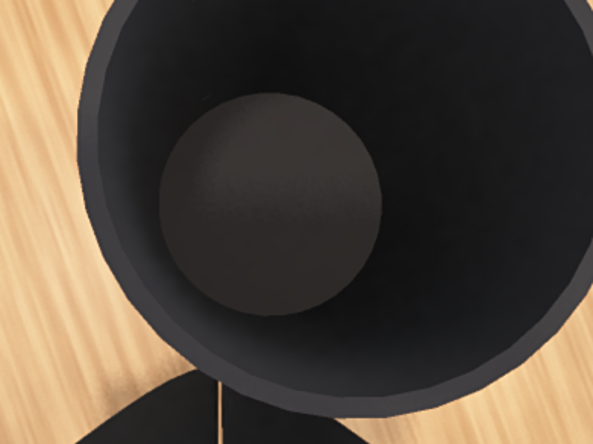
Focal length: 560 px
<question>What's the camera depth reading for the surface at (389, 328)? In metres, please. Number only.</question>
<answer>0.124</answer>
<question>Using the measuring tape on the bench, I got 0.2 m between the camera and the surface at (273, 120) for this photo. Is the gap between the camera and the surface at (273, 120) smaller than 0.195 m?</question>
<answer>no</answer>
